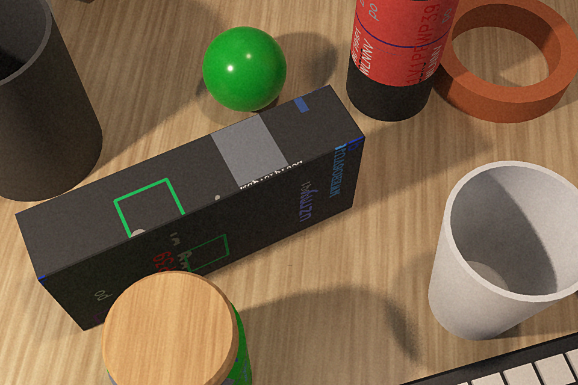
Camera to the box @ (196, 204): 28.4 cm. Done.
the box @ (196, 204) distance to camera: 28.4 cm.
